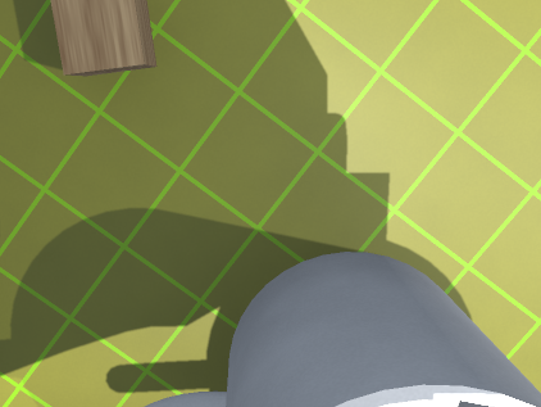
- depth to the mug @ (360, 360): 12 centimeters
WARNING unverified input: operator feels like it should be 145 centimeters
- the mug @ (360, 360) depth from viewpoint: 12 centimeters
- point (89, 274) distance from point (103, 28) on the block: 8 centimeters
